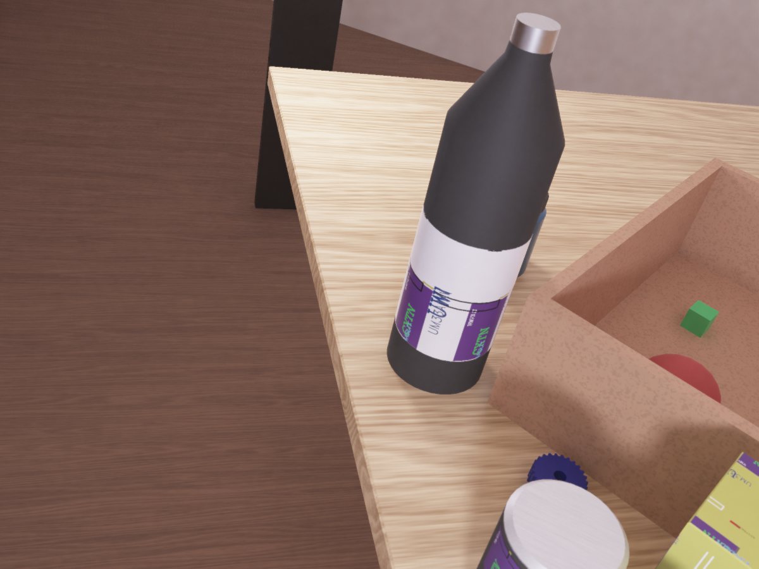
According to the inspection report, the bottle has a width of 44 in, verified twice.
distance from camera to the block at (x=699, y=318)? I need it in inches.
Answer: 31 in
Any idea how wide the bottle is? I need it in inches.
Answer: It looks closer to 3.3 in, so I'd double-check that 44 in.
